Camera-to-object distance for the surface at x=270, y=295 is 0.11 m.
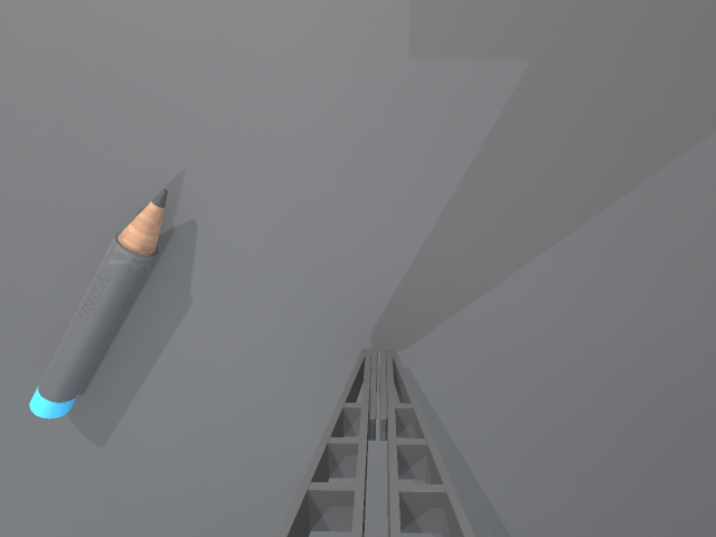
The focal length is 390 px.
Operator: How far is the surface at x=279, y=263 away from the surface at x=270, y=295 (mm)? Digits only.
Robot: 10
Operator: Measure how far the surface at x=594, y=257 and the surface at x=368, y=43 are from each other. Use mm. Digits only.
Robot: 79
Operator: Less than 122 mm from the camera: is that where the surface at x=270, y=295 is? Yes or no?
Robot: Yes
